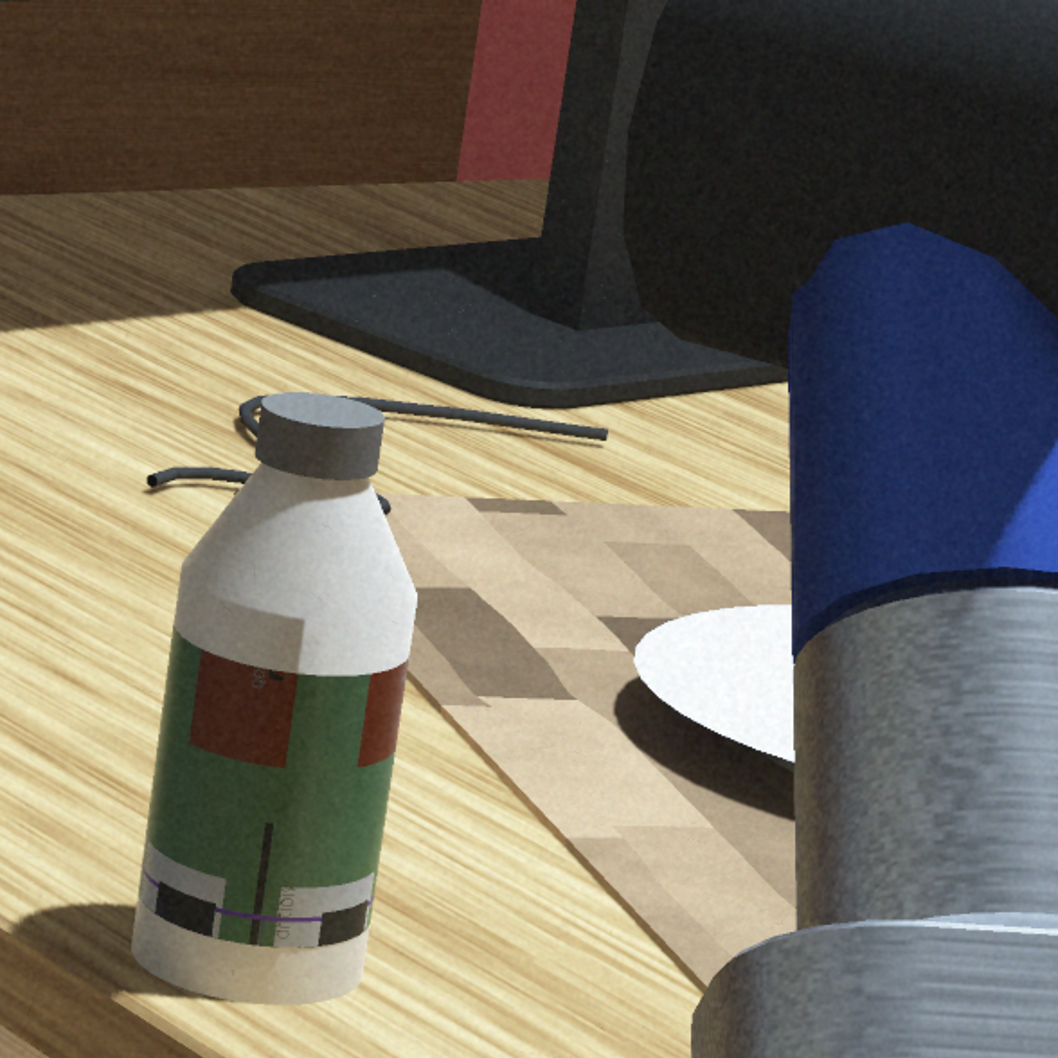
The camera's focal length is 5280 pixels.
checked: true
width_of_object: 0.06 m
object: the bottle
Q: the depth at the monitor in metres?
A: 2.1
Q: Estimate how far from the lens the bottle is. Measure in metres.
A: 1.33
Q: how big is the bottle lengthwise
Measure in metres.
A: 0.16
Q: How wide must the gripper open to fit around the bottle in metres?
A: 0.06
